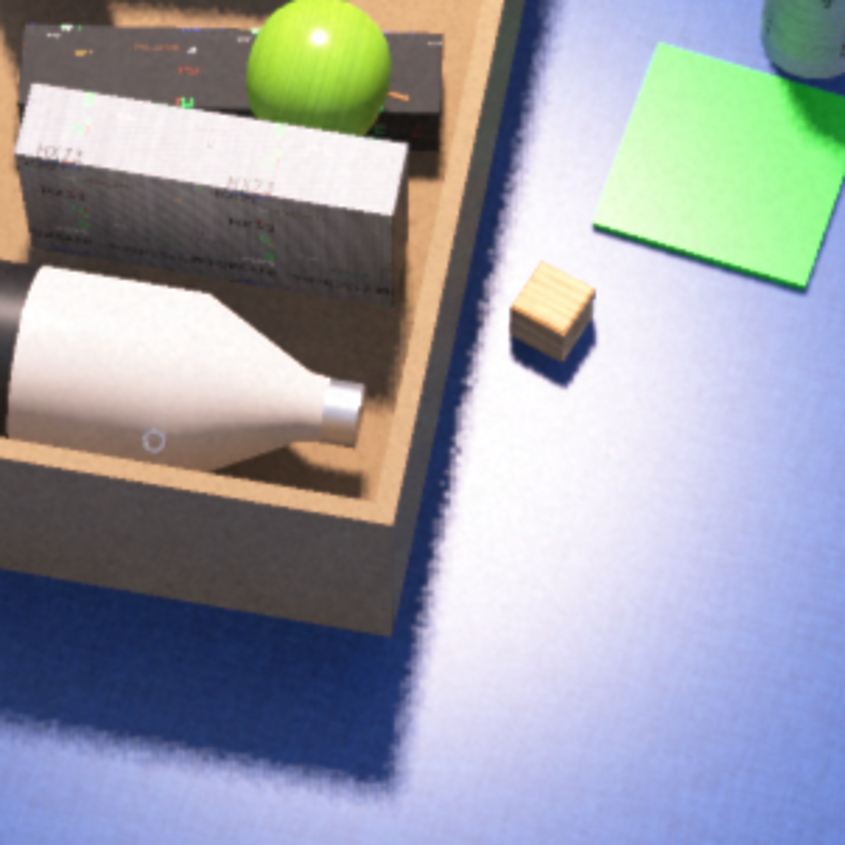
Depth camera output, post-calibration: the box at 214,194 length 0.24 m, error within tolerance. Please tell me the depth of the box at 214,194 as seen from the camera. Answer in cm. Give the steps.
Real size: about 24.0 cm (as stated)
Opposite edges: (18, 162), (408, 227)
Size in pixels = sqrt((408 - 18)^2 + (227 - 162)^2) = 395 px
Focal length: about 4290 px
Distance from the camera = focal length * real size / size in pixels = 4290 * 24.0 / 395 = 260.7 cm
